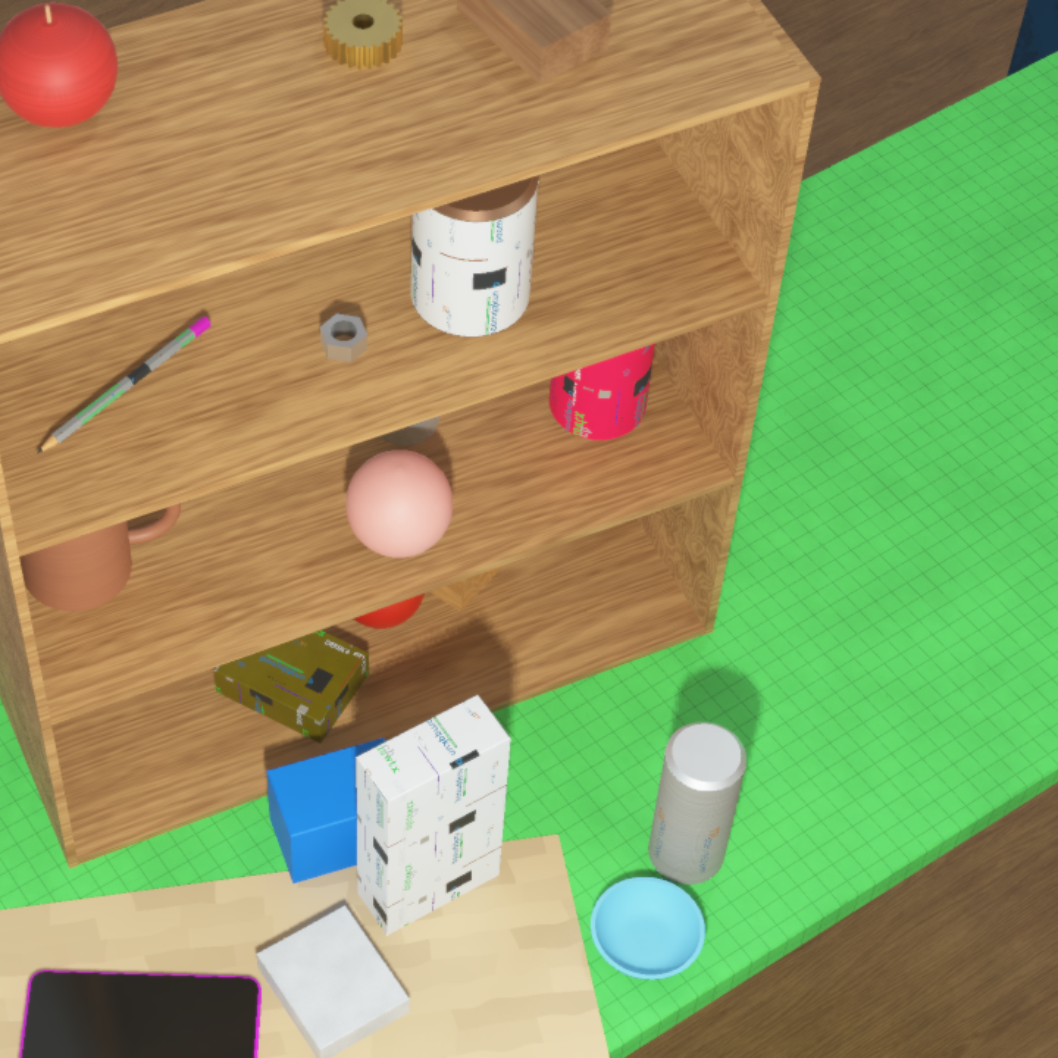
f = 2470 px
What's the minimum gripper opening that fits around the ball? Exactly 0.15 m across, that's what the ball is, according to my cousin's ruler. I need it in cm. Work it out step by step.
Real span = 15.0 cm (given)
No estimate is needed, so the answer is 15.0 cm.
